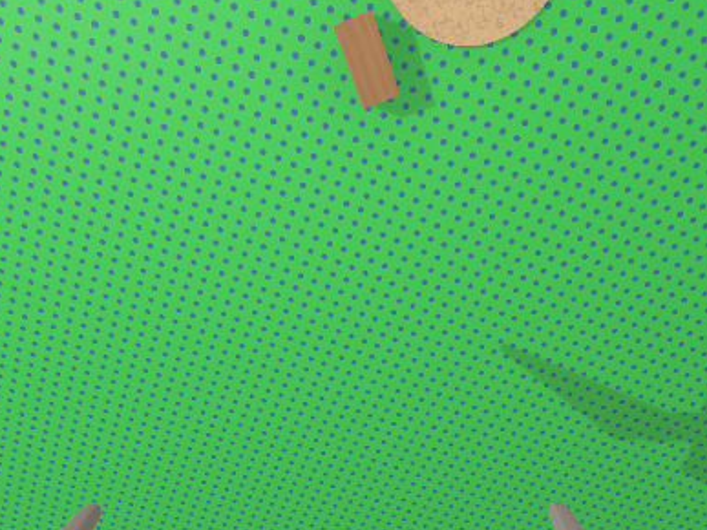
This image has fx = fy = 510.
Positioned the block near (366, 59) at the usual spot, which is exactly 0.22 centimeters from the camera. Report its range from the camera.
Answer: 0.22 centimeters can't be right. It looks like about 23.4 centimeters.
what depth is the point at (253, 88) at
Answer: Approximately 26.8 centimeters
